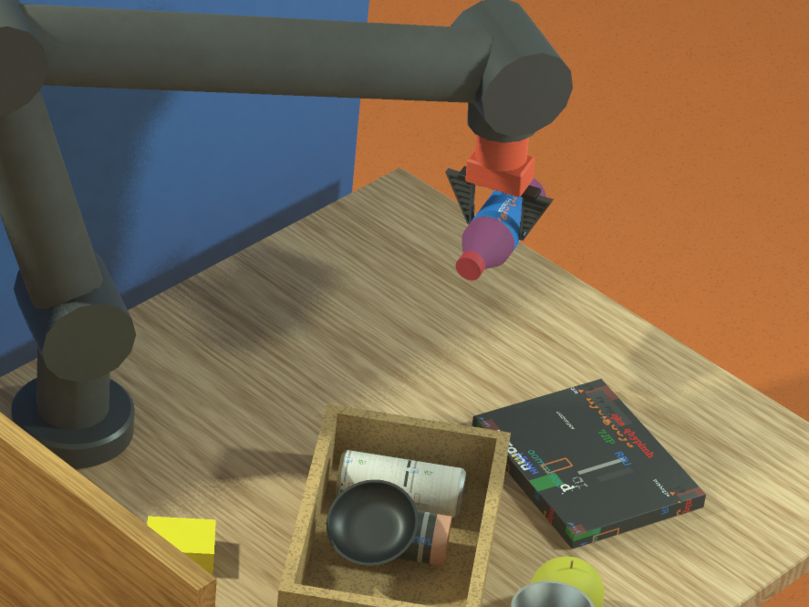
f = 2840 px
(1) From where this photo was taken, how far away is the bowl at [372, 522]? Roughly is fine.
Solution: approx. 296 centimeters
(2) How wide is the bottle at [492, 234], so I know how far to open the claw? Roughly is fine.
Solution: approx. 6 centimeters
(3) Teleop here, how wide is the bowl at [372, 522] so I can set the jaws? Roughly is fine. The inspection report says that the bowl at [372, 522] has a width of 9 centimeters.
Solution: 9 centimeters
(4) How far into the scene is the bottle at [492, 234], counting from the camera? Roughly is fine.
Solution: approx. 299 centimeters
